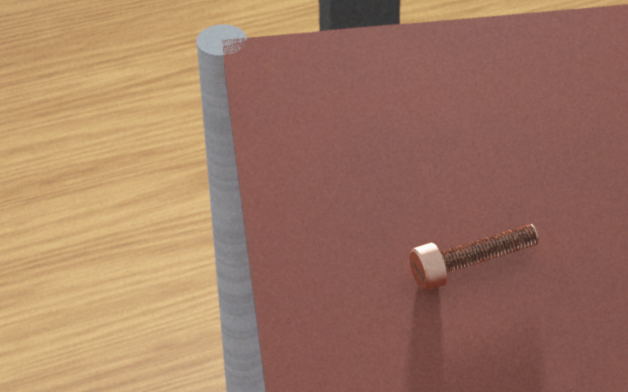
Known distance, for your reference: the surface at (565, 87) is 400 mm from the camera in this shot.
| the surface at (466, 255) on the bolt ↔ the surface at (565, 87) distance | 69 mm |
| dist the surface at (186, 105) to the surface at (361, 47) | 2153 mm |
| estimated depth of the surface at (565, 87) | 400 mm |
